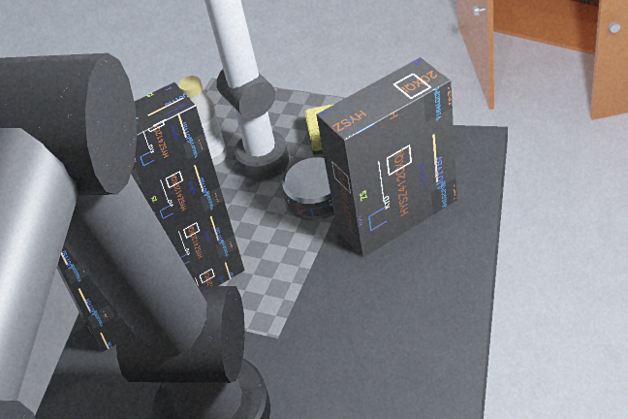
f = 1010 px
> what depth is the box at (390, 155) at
119.8 centimeters
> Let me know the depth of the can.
133.3 centimeters
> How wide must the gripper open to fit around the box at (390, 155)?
17.3 centimeters
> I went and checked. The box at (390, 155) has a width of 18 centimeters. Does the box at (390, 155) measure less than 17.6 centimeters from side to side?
No
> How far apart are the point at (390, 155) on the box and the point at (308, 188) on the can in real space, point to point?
18 centimeters
